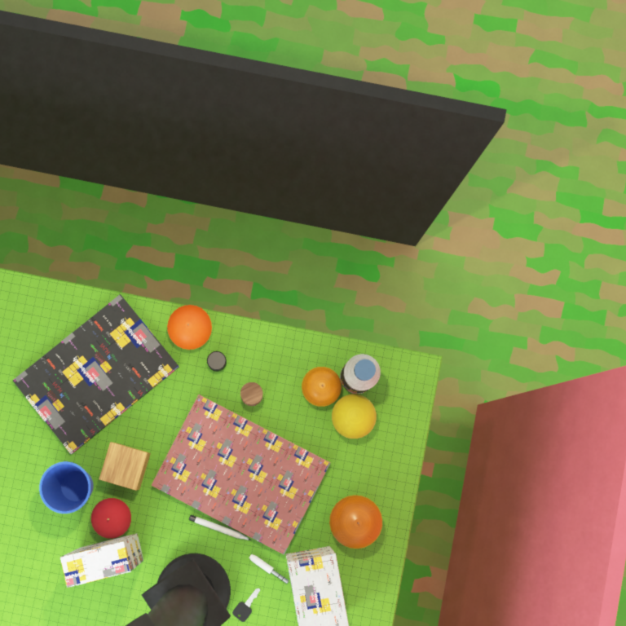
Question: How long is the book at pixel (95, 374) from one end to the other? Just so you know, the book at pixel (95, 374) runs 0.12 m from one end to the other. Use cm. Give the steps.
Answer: Physical size: about 12.0 cm, as given
So the length is 12.0 cm.
